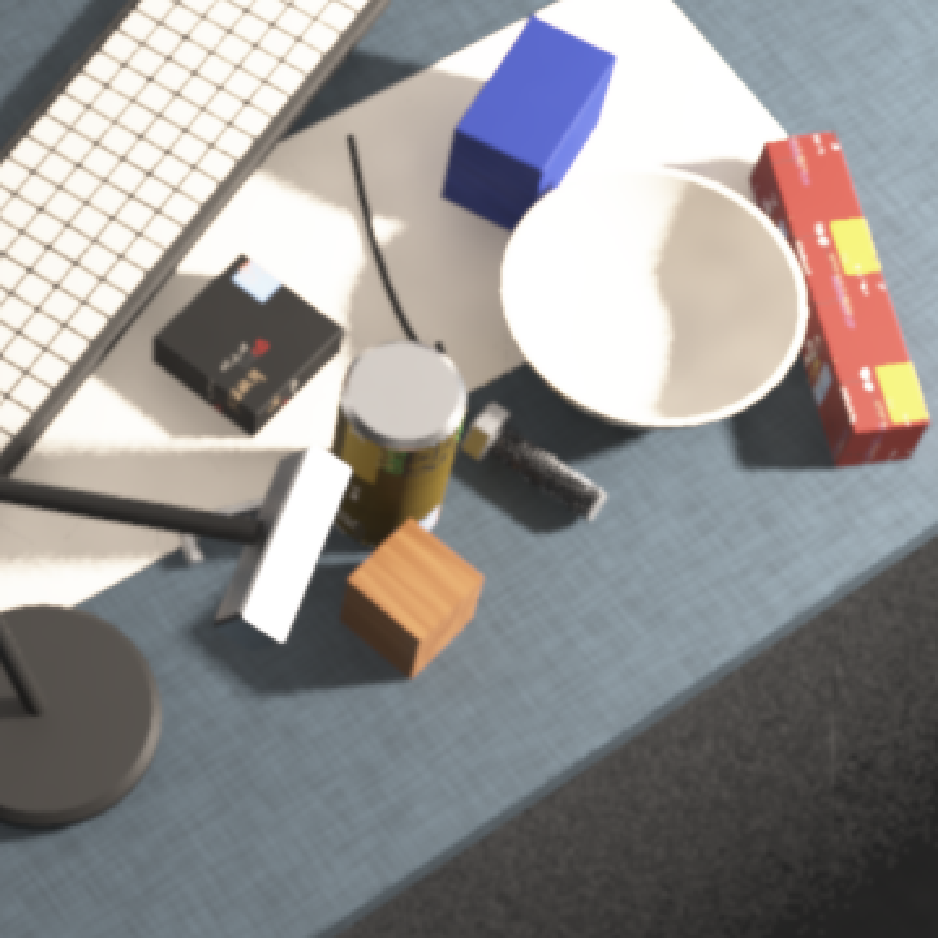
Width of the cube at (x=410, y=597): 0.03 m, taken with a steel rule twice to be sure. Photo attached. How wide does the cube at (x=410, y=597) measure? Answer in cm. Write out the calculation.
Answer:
True size = 3.0 cm, as given
There's nothing to calculate: the width is 3.0 cm.
